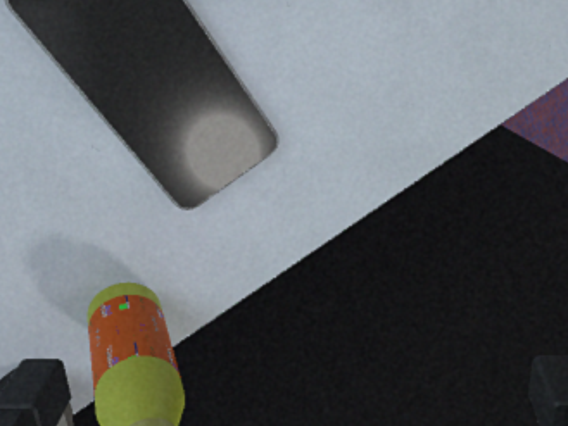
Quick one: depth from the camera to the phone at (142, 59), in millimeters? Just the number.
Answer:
377
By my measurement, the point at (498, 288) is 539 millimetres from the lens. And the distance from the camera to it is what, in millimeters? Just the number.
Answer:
539
